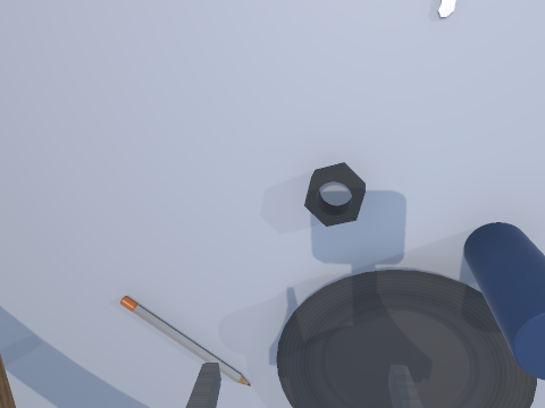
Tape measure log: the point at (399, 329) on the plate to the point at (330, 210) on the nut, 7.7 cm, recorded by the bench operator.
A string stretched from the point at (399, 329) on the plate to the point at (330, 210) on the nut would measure 7.7 cm.
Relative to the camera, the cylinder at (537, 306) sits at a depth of 10.8 cm.
